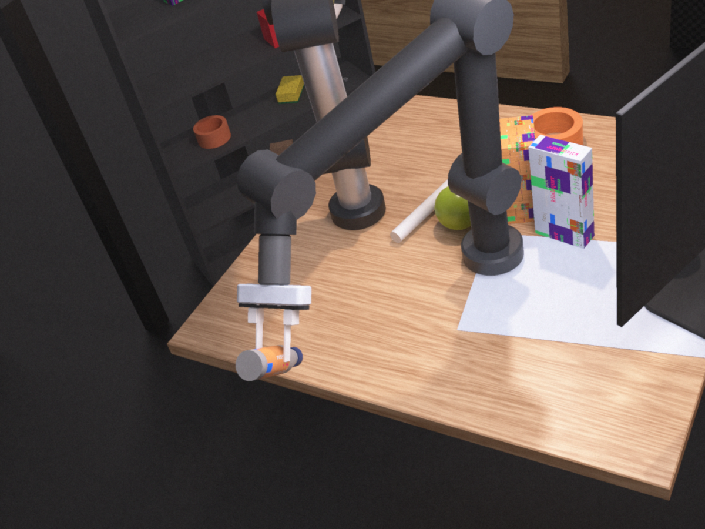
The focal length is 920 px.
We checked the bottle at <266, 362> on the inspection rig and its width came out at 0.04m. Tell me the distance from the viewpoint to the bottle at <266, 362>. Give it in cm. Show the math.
Actual size ≈ 4.0 cm, as given
Edge pixels: (266, 347), (272, 375)
Apparent size = sqrt((272 - 266)^2 + (375 - 347)^2) = 29 px
Distance from the camera = focal length * actual size / apparent size = 920 * 4.0 / 29 = 126.9 cm
